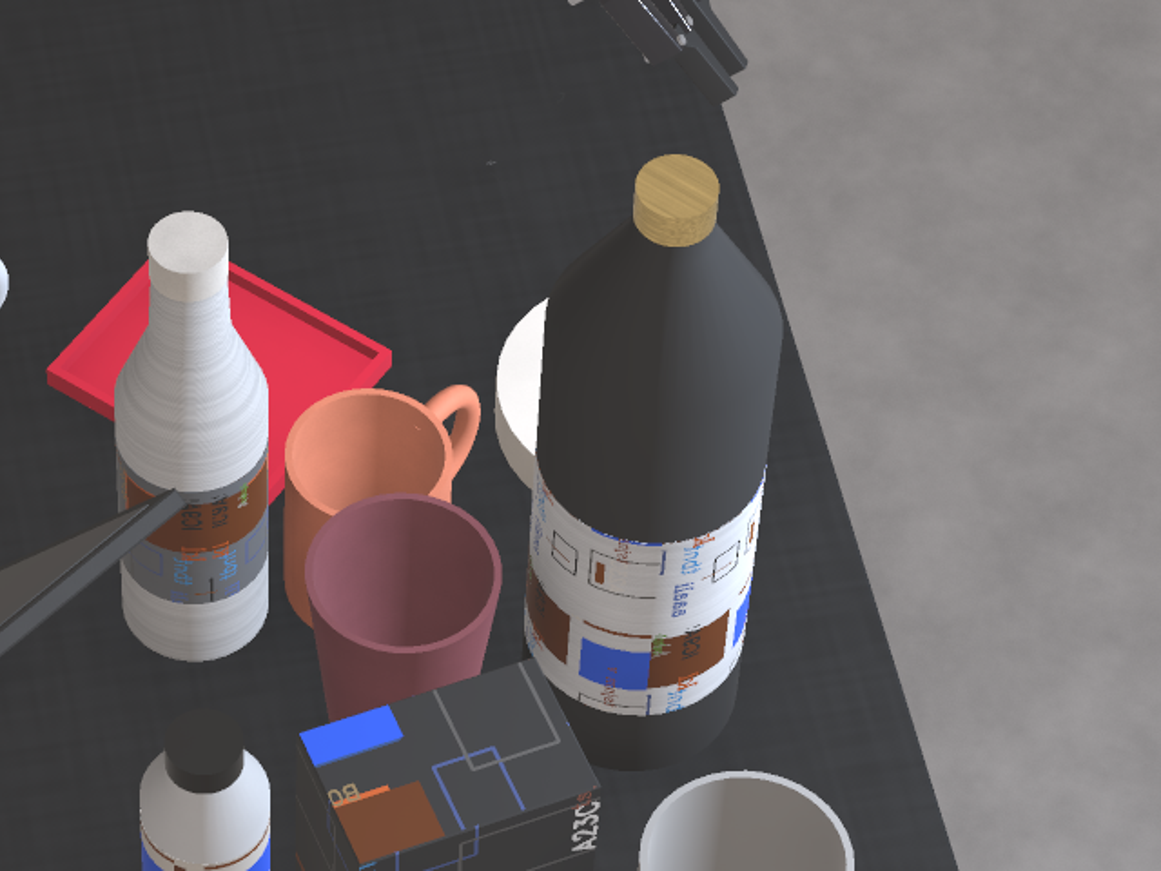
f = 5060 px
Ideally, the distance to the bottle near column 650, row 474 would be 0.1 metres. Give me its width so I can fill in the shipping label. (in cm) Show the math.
Depth ~ 190.7 cm
Opposite edges: (535, 454), (765, 470)
Size in pixels = sqrt((765 - 535)**2 + (470 - 454)**2) = 231 px
Physical size = depth * size in pixels / focal length = 190.7 * 231 / 5060 = 8.7 cm
